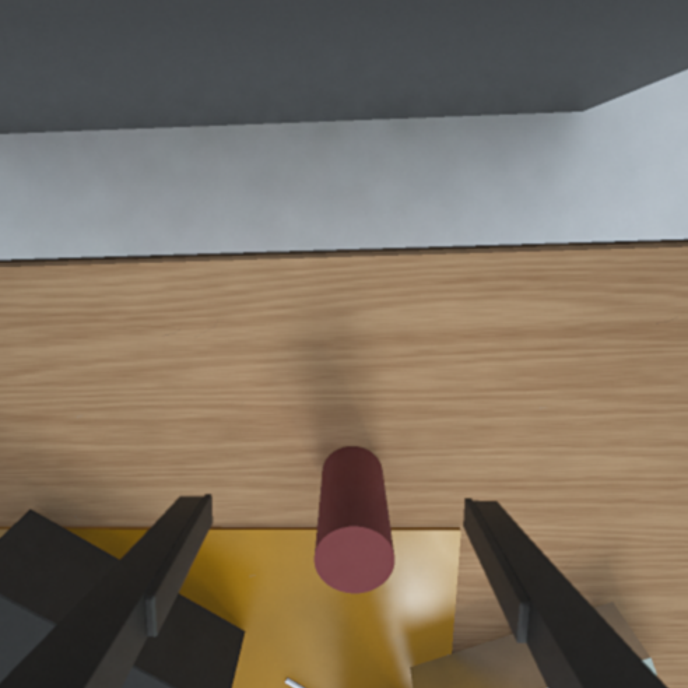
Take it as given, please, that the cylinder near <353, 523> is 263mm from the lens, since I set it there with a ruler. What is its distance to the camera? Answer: 263mm
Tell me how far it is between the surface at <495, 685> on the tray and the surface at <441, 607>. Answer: 65mm
